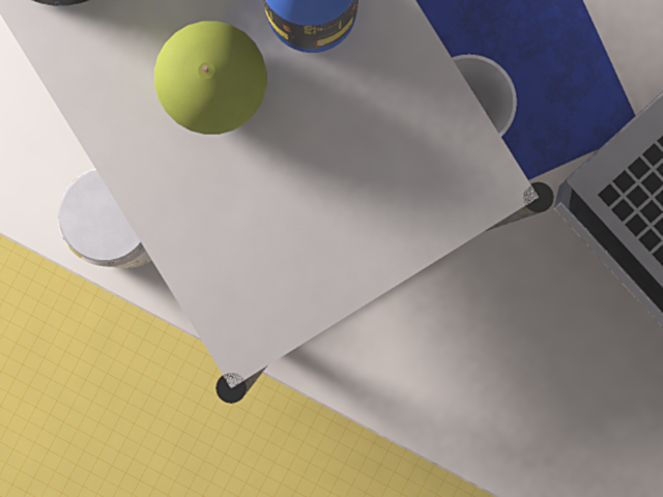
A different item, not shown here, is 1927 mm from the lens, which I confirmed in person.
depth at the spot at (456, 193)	795 mm
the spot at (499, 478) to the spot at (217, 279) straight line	657 mm
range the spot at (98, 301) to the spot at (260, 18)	1412 mm
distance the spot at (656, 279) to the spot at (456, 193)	626 mm
